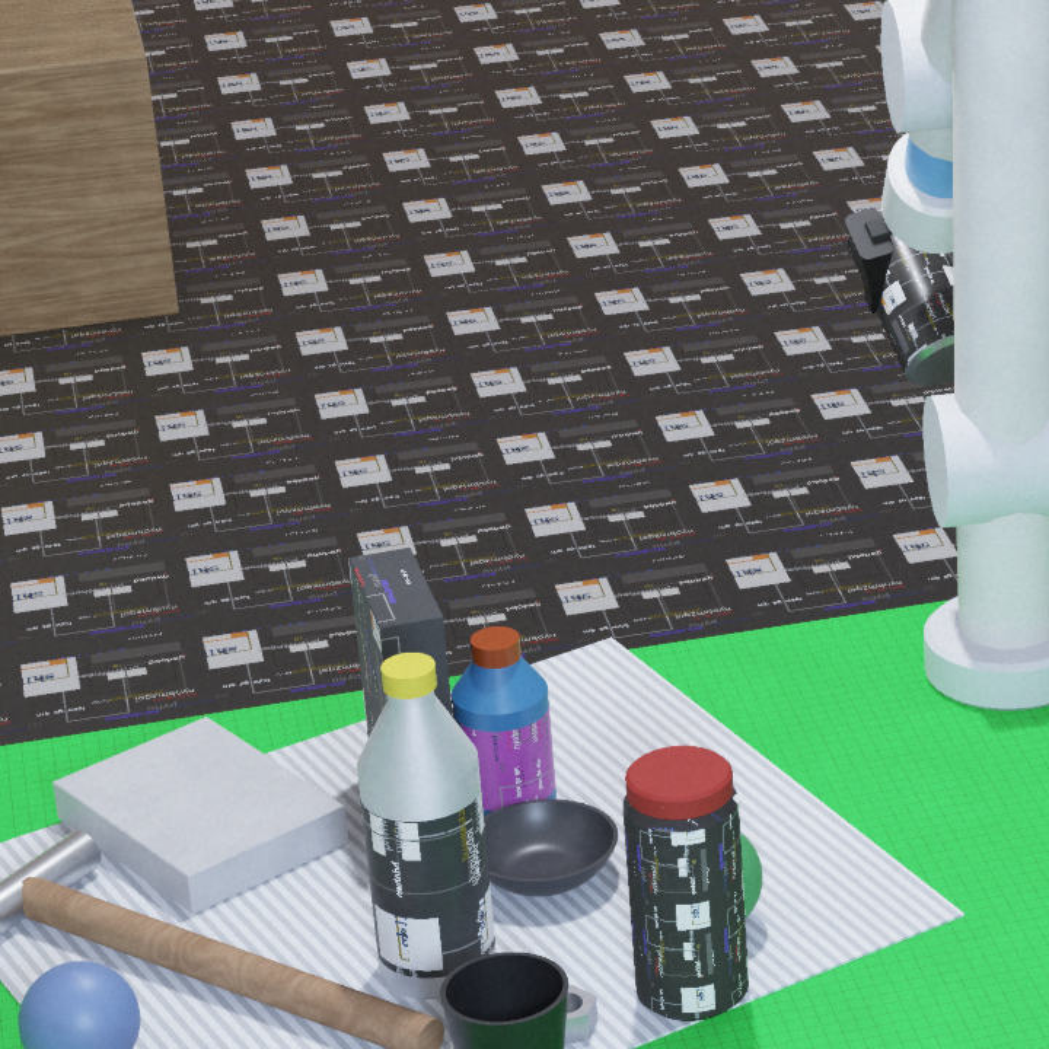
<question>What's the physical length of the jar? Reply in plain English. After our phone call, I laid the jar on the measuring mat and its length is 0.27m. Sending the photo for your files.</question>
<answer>The span of the jar along its longest direction is 0.27m.</answer>
